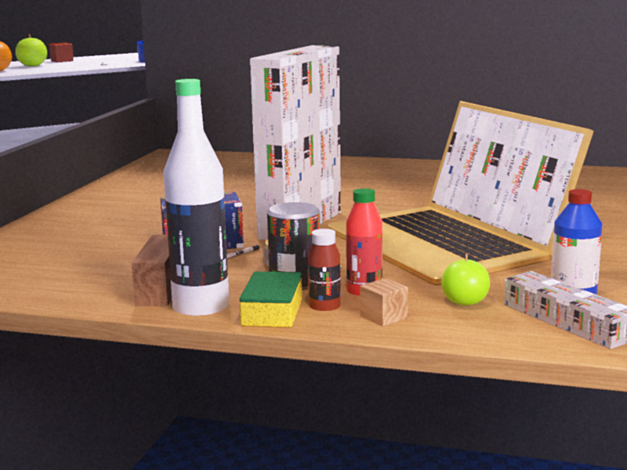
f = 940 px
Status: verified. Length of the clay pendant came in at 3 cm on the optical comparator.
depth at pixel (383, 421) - 229.6 cm
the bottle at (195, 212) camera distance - 118.6 cm
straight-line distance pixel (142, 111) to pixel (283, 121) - 77.3 cm
